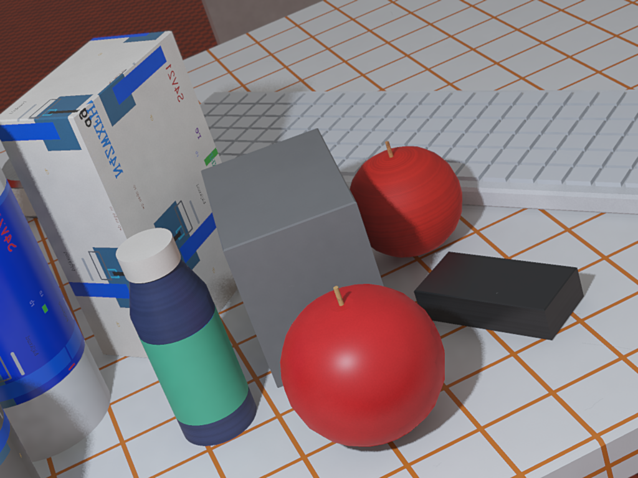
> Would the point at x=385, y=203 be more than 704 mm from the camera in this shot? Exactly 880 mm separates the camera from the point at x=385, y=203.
yes
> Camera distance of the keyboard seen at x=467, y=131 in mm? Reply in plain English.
That's 1030 mm.
